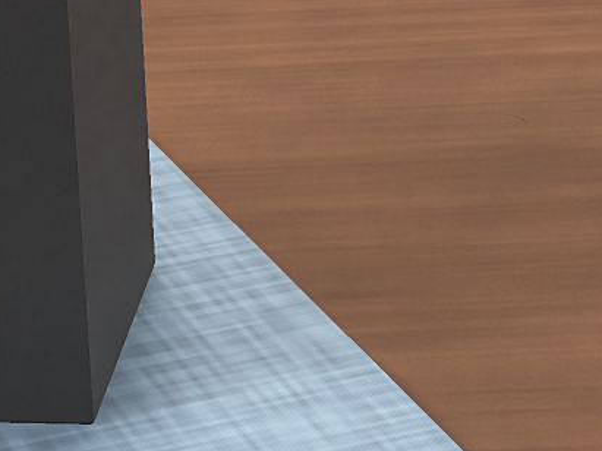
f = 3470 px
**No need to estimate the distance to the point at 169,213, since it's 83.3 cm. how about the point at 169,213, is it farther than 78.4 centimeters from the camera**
yes

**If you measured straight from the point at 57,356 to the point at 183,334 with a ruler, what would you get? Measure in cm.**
I get 5.3 centimeters.

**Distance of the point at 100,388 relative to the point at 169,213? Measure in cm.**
Straight line: 10.7 centimeters.

